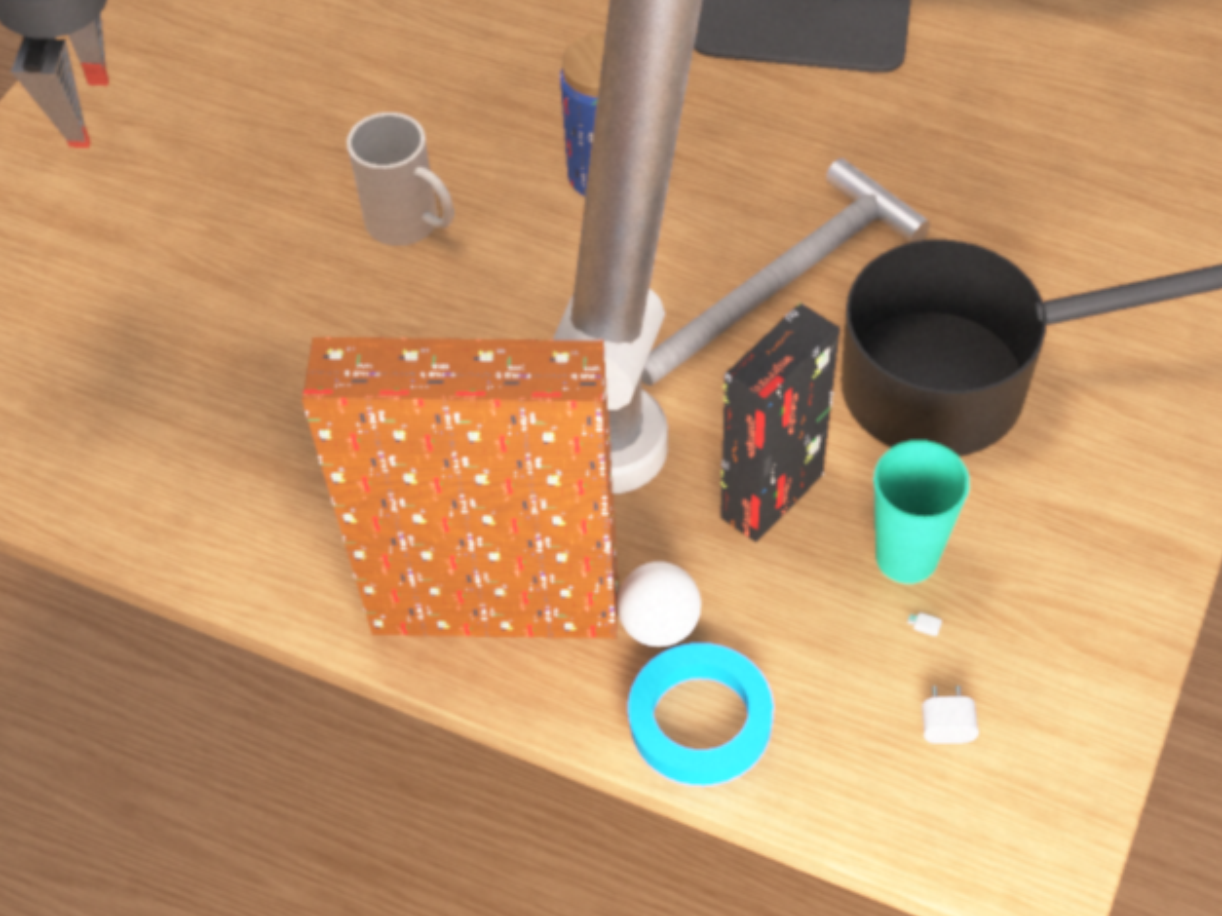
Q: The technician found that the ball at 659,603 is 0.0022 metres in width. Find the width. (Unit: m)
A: 0.0022 metres can't be right. It looks like about 0.06 metres.
